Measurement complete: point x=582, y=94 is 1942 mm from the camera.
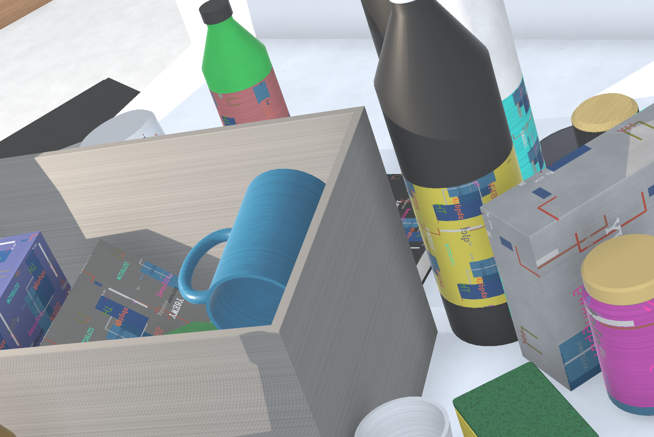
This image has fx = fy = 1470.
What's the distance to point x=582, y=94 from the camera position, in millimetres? 1942 mm.
